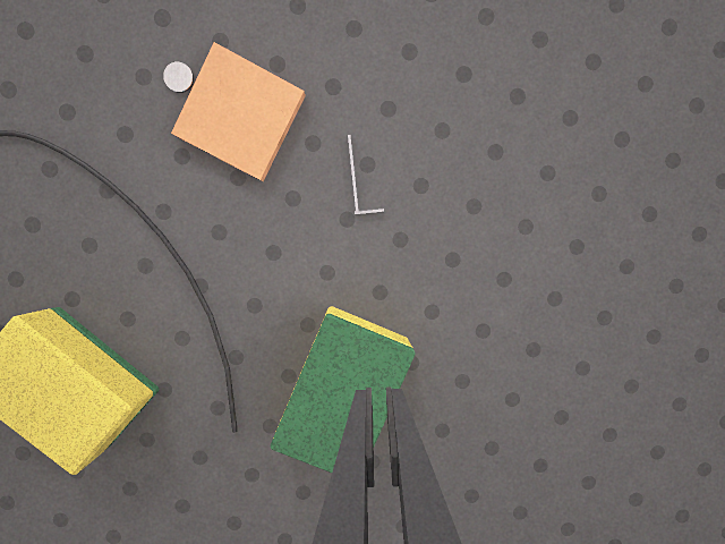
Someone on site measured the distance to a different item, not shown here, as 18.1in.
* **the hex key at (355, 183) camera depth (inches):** 9
